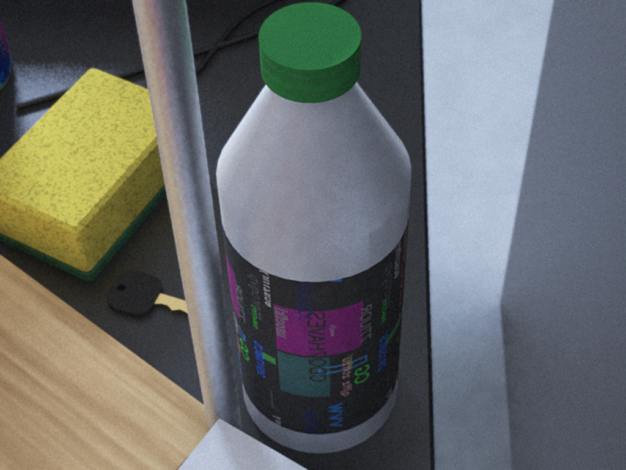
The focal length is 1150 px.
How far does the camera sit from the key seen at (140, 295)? about 50.9cm
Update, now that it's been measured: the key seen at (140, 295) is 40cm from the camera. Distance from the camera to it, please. 40cm
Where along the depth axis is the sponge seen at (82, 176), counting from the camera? about 40cm
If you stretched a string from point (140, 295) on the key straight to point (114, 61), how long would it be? about 12.7cm
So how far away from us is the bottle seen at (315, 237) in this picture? about 28.1cm
